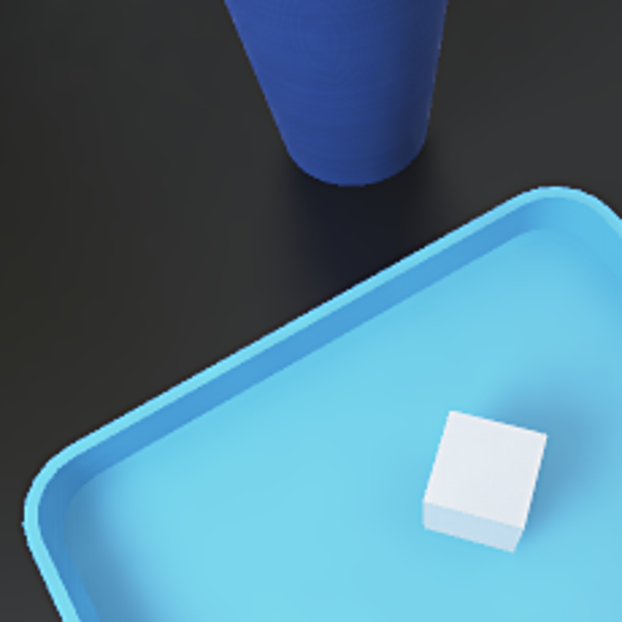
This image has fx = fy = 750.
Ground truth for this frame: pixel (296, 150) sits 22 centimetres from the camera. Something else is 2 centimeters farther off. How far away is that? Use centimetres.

24 centimeters

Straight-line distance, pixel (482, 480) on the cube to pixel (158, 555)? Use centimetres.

7.8 centimeters

